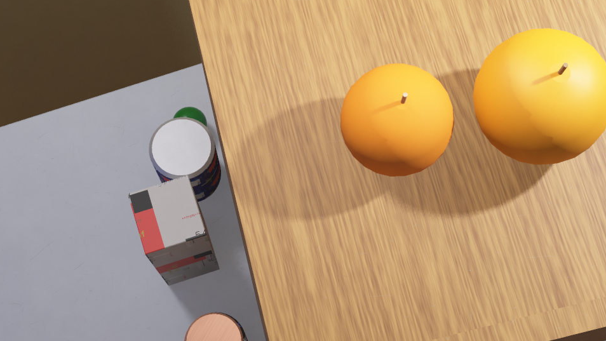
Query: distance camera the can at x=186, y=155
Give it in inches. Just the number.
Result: 40.4
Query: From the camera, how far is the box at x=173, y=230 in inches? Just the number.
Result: 36.3
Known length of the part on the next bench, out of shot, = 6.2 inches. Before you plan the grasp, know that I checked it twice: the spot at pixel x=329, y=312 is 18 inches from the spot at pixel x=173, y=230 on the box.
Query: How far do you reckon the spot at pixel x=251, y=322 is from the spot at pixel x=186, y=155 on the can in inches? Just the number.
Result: 9
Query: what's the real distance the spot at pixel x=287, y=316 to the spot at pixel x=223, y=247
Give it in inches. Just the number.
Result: 25.1
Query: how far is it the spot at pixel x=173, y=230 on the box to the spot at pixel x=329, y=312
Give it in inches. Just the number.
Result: 18
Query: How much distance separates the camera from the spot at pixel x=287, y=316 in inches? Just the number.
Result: 21.6
